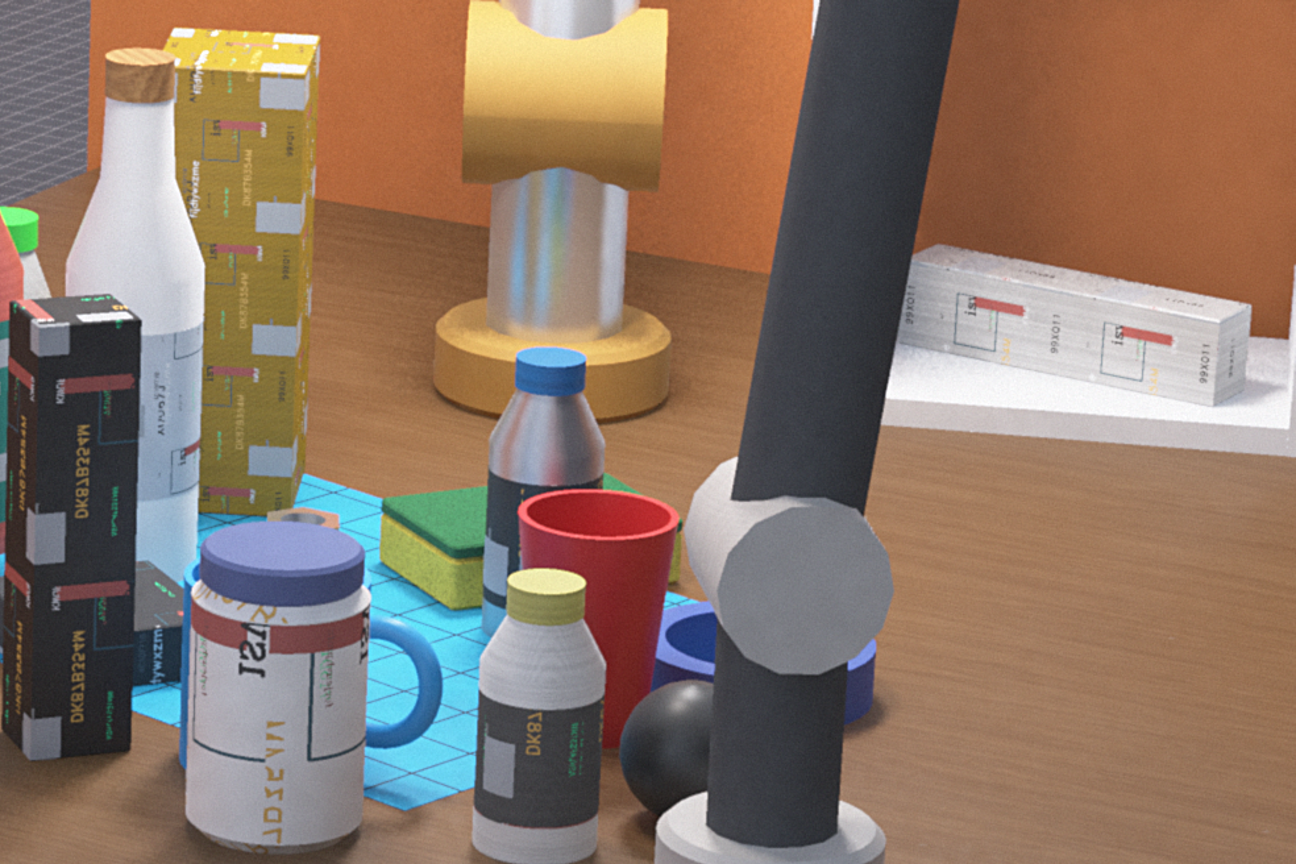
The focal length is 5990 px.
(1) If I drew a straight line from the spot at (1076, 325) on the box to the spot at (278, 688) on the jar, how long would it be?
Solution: About 2.5ft.
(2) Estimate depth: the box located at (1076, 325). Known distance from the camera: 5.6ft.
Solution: 5.6ft.
